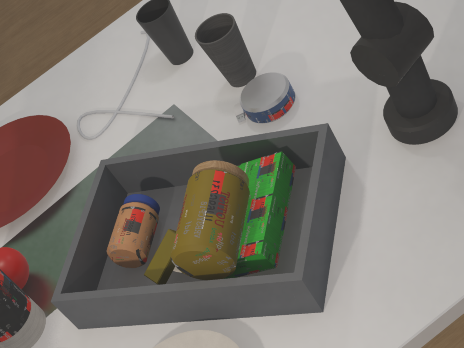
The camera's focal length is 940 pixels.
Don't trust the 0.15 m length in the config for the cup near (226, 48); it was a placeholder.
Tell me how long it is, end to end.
0.12 m

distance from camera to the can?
1.46 m

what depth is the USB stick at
1.51 m

